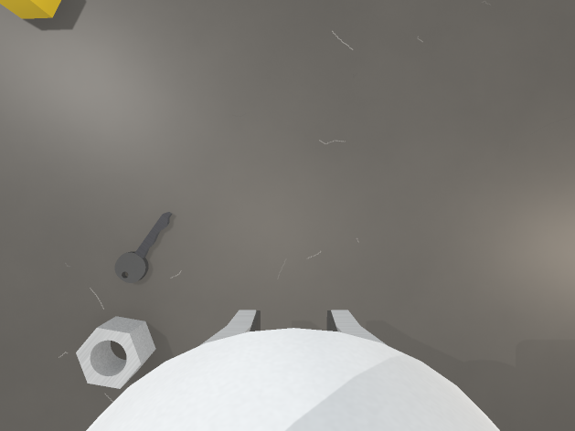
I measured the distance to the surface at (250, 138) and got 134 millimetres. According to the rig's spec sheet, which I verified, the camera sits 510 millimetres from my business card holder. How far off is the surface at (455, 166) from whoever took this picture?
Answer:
Roughly 132 millimetres
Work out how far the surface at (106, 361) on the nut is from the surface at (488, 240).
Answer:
Roughly 192 millimetres
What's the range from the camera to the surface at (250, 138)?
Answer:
134 millimetres
